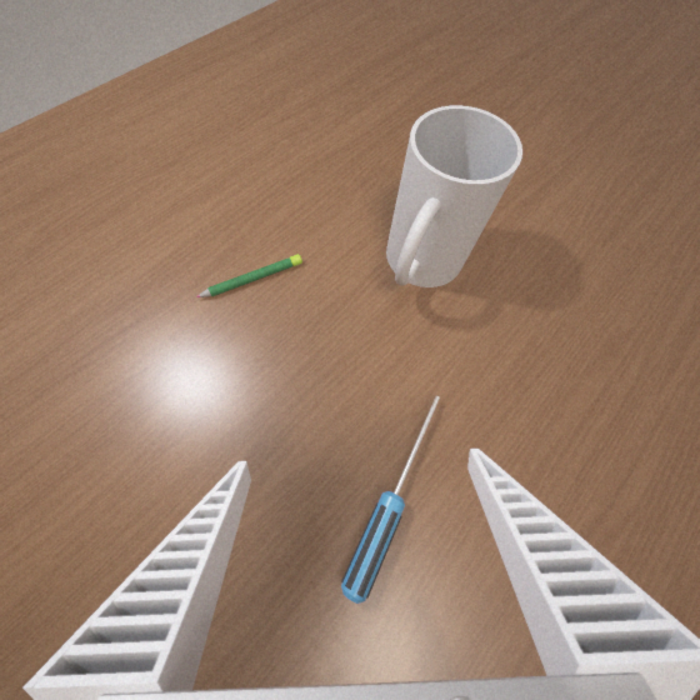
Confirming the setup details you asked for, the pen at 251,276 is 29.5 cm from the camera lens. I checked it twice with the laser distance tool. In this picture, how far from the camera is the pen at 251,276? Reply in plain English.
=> The pen at 251,276 has a depth from the camera of 29.5 cm.
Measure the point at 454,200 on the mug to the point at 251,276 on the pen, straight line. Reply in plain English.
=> A straight line from the point at 454,200 on the mug to the point at 251,276 on the pen would be 16.9 cm long.
